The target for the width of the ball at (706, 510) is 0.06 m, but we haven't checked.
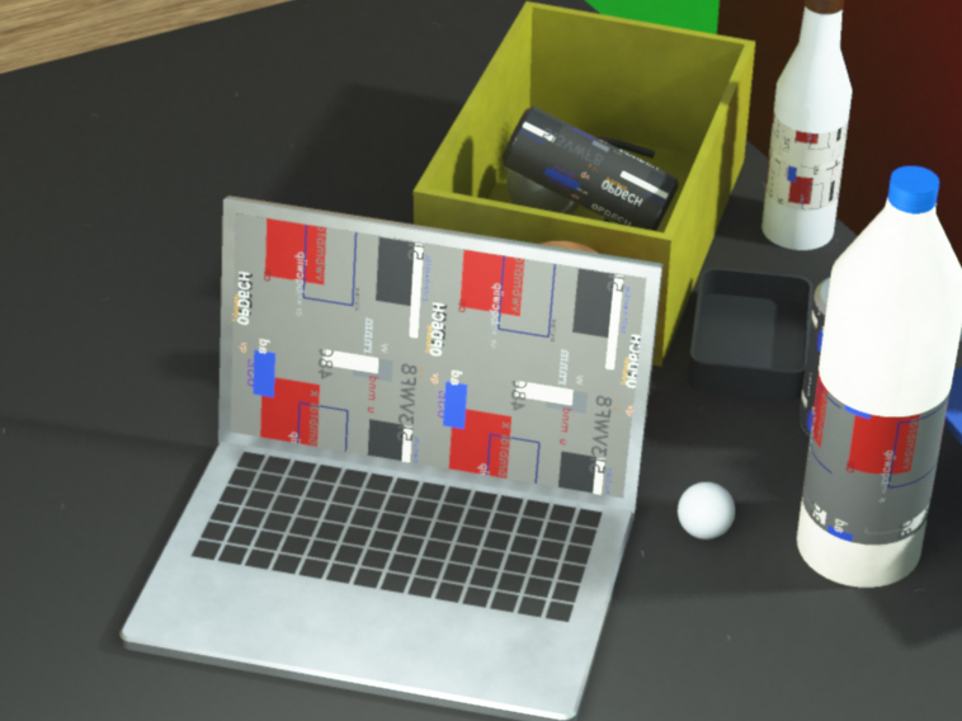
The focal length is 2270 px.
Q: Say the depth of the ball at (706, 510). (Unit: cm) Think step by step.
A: True span ~ 3.9 cm
Endpoints: (678, 510), (734, 510)
Apparent span = 734 - 678 = 56 px
Distance from the camera = focal length * true span / apparent span = 2270 * 3.9 / 56 = 158.1 cm
